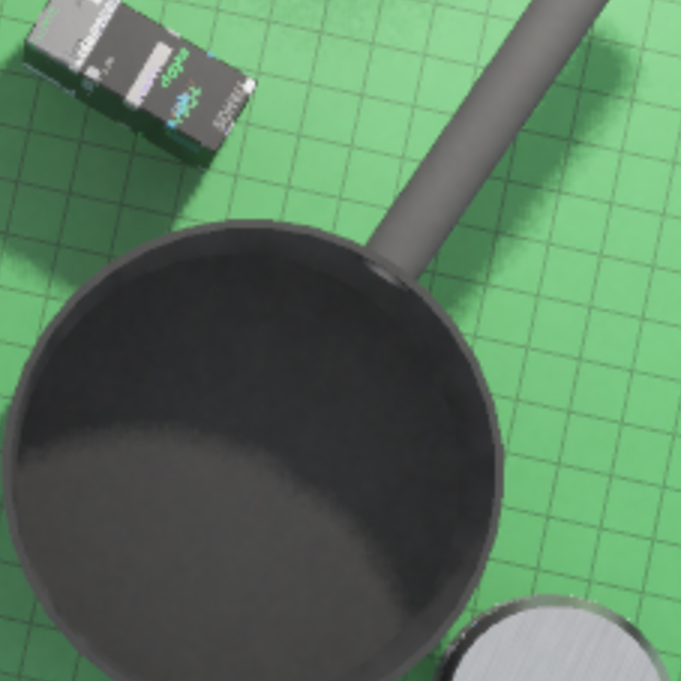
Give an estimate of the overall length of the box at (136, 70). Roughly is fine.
around 8 cm
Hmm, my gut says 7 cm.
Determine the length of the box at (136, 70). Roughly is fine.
It measures roughly 8 cm.
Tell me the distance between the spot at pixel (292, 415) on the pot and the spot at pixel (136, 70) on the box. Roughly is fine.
They're about 15 cm apart.
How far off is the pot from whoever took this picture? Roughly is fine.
It's roughly 162 cm from the lens.
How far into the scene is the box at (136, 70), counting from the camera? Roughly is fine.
155 cm or so.
